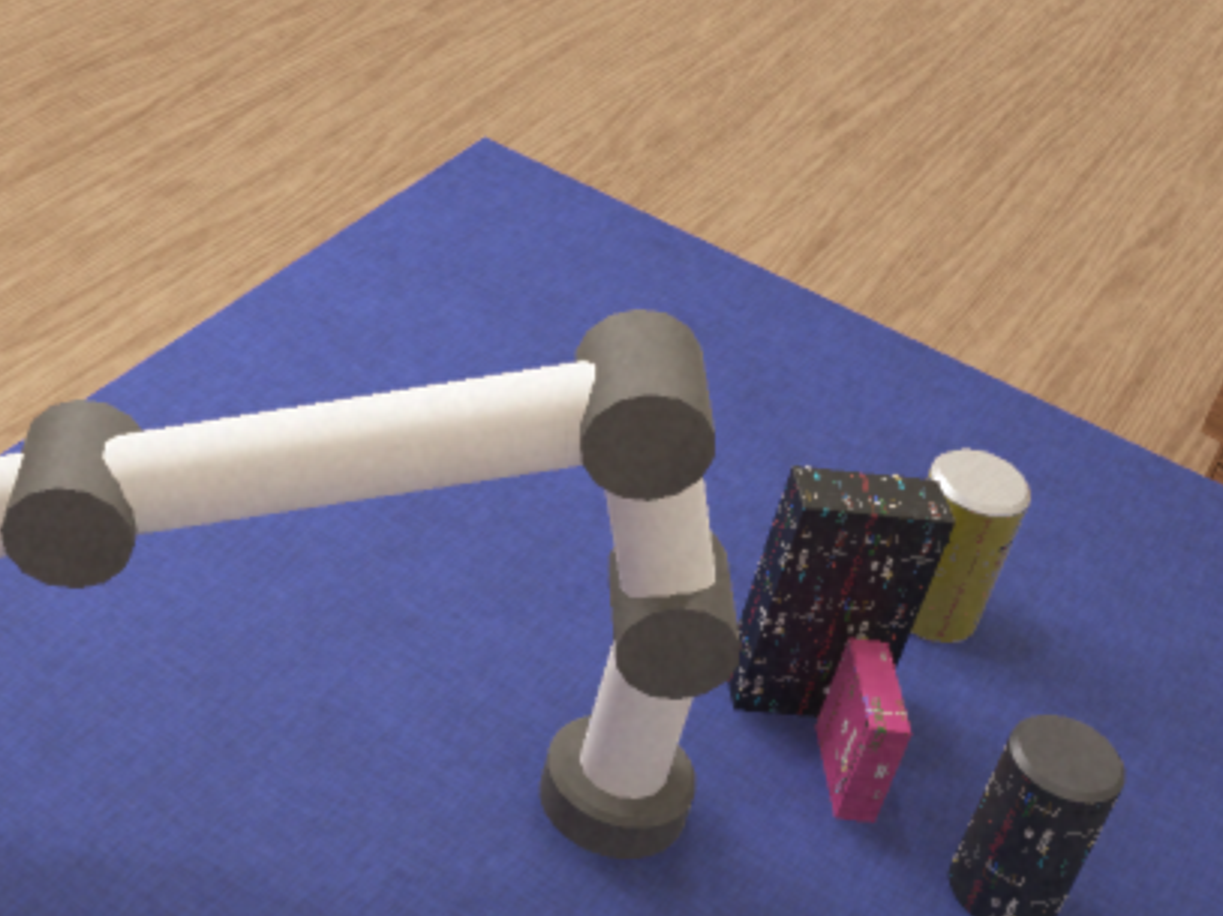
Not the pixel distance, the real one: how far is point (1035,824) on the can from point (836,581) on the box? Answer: 7.3 inches
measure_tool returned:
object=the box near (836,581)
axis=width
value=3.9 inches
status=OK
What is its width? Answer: 3.9 inches
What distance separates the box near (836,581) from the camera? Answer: 50.3 inches
